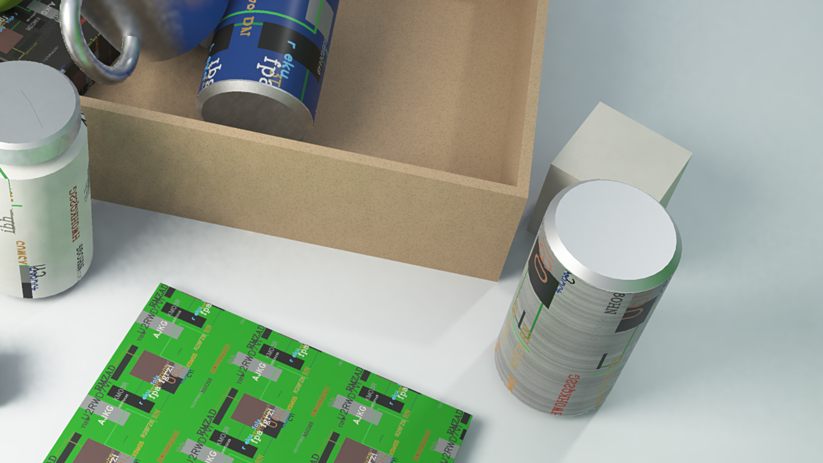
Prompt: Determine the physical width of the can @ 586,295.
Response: 6.4 centimeters, roughly.

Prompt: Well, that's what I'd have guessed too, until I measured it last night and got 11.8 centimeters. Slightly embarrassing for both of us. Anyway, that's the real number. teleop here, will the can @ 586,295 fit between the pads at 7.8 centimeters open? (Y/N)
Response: N

